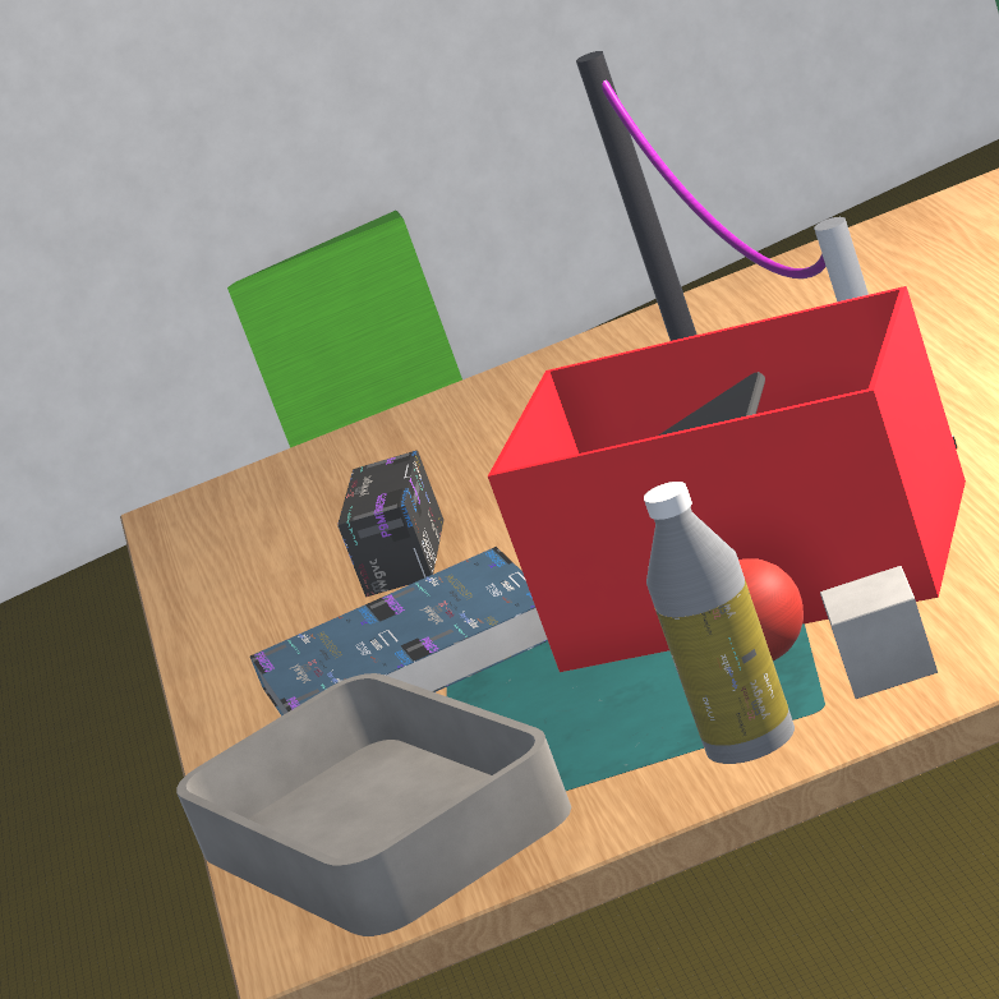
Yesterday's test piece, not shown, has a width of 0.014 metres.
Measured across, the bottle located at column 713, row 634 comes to 0.06 metres.
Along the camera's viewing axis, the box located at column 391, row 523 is 2.59 metres out.
